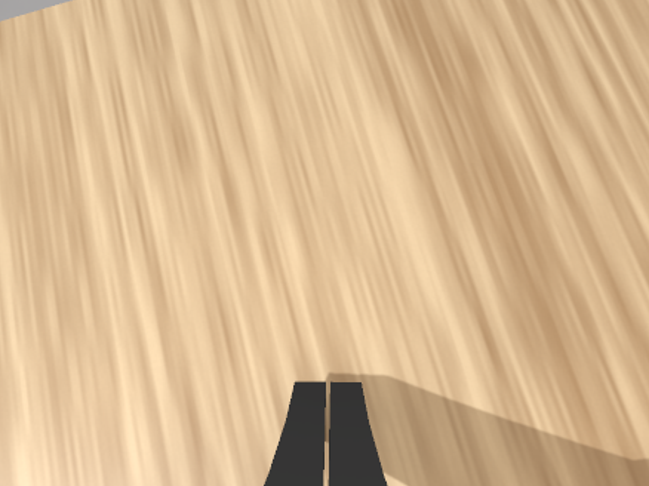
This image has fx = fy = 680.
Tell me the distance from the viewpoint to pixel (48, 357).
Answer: Approx. 153 mm.
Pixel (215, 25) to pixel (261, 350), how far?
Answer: Approx. 87 mm.
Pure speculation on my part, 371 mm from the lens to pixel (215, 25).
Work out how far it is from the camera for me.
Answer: Approx. 180 mm.
